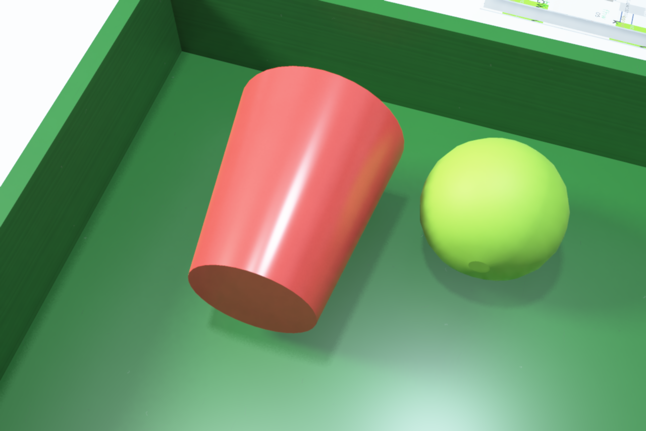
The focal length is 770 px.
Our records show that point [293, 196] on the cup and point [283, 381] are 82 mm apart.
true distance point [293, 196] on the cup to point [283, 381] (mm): 82
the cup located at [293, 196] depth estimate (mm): 282
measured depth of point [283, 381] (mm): 314
